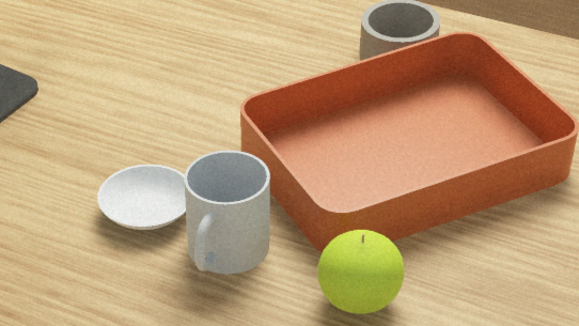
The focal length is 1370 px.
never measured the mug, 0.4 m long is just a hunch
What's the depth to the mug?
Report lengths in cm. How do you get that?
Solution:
Real size: about 12.6 cm
Endpoints: (227, 151), (227, 273)
Size in the image = 273 - 151 = 122 px
Distance from the camera = focal length * real size / size in the image = 1370 * 12.6 / 122 = 141.5 cm
